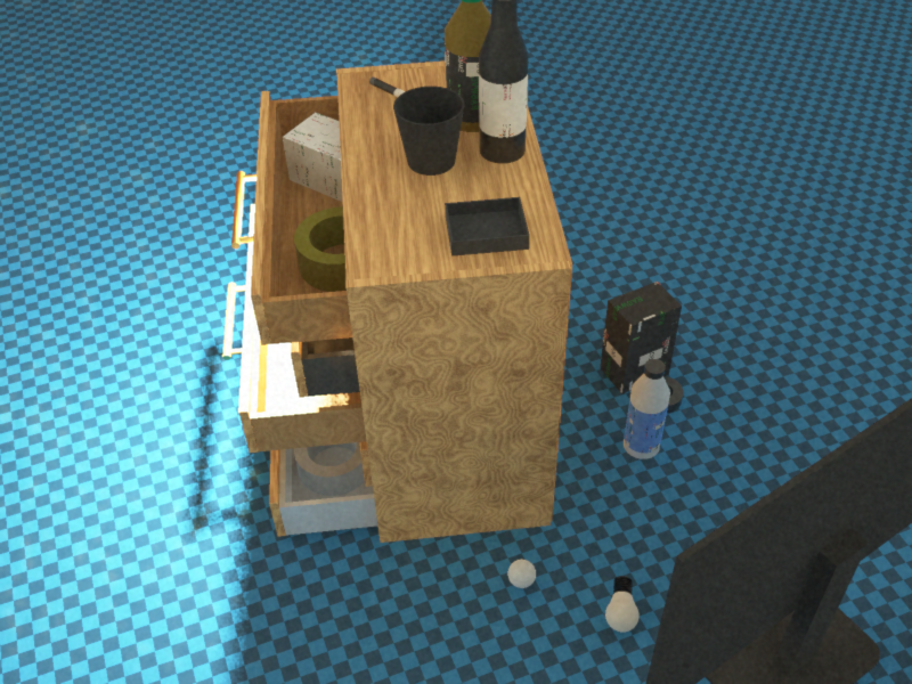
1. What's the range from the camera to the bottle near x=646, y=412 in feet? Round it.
5
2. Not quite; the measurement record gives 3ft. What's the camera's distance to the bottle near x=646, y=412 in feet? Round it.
3
